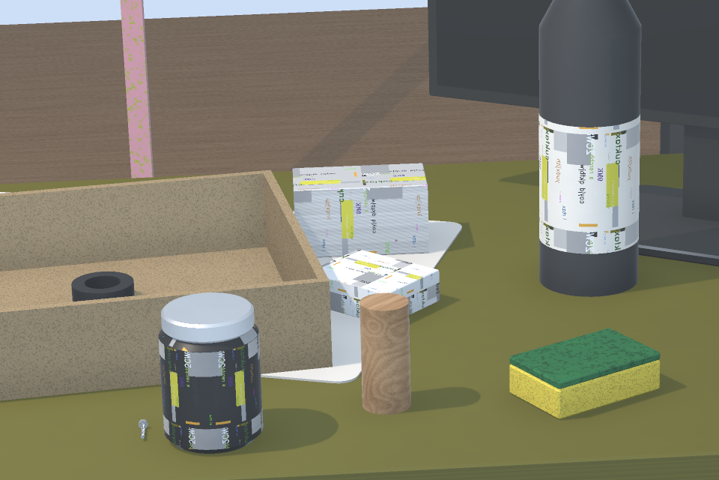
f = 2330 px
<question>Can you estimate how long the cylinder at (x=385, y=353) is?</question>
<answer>0.09 meters</answer>
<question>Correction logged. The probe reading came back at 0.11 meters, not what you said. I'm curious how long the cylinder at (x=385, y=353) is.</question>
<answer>0.11 meters</answer>
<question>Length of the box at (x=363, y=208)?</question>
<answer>0.14 meters</answer>
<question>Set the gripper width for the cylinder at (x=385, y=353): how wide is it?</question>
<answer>0.04 meters</answer>
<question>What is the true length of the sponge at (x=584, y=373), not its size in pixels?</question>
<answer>0.14 meters</answer>
